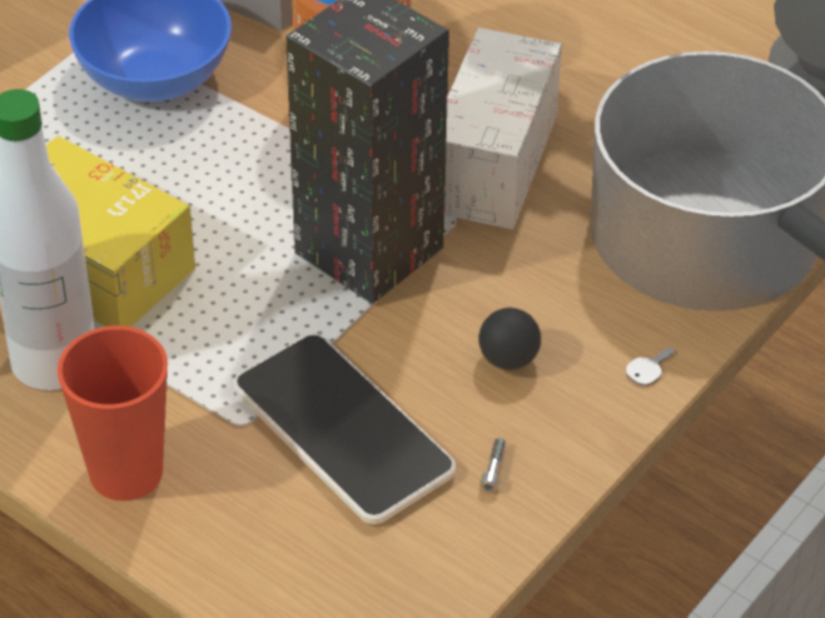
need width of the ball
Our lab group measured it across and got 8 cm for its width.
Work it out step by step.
Real span ≈ 8.0 cm, as given
Answer: 8.0 cm
